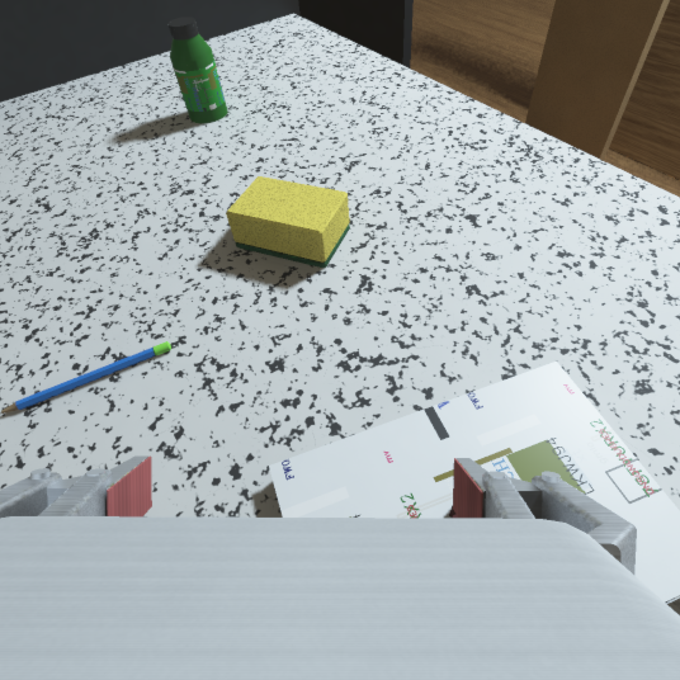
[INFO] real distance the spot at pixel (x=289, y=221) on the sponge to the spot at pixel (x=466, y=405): 202 mm.
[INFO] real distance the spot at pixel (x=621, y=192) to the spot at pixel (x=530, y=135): 125 mm.
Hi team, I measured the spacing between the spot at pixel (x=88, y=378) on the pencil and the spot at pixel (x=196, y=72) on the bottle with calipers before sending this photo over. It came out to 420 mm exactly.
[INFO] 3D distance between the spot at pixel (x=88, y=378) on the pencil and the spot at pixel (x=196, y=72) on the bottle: 420 mm.
